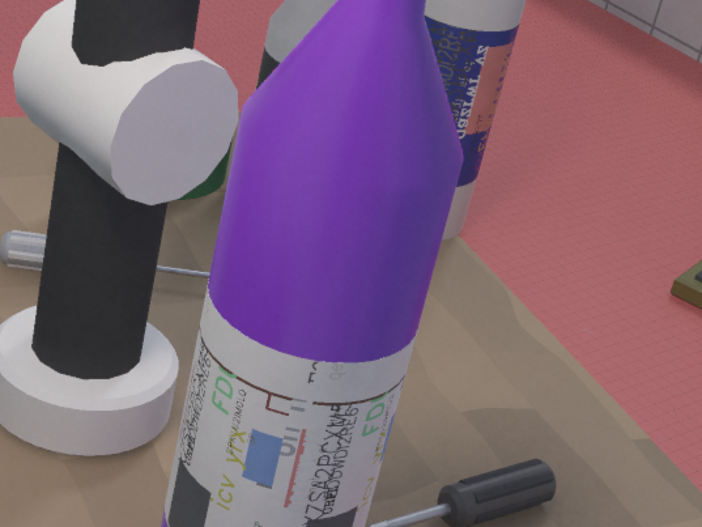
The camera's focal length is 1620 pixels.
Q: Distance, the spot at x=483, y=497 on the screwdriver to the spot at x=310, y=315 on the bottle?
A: 0.222 m.
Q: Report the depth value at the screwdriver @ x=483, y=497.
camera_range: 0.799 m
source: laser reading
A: 0.799 m.
